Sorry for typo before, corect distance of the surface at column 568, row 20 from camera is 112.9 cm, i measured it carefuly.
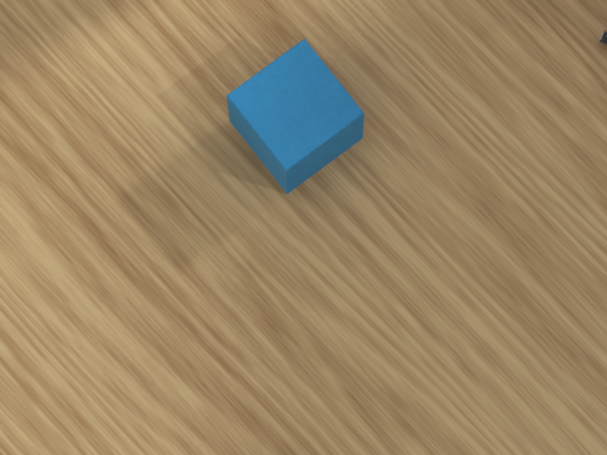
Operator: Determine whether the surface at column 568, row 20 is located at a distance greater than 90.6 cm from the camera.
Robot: yep
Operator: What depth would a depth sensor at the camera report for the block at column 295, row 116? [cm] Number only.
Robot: 107.8
